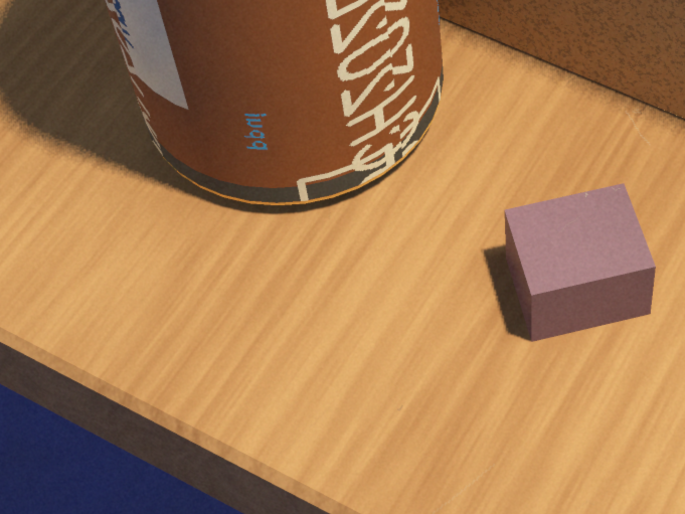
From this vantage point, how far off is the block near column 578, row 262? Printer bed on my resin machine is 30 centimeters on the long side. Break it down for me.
True size ≈ 2.6 cm
Opposite edges: (512, 277), (646, 245)
Size in pixels = √((646 - 512)² + (277 - 245)²) = 138 px
Focal length ≈ 1520 px
Distance = focal length · true size / size in pixels = 1520 · 2.6 / 138 = 28.6 cm
